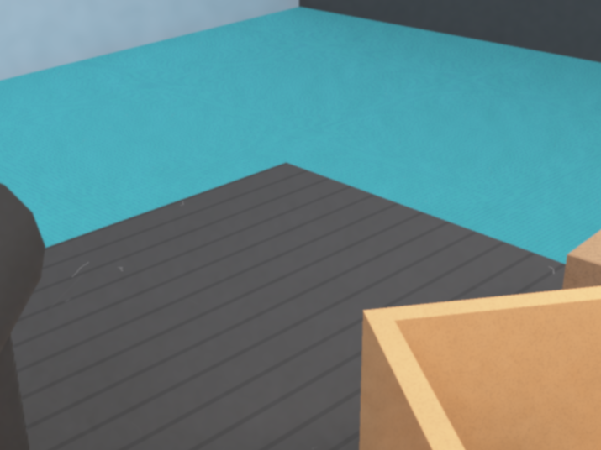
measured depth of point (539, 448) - 472 millimeters.
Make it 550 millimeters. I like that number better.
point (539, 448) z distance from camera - 472 millimeters.
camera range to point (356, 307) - 675 millimeters.
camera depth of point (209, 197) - 857 millimeters.
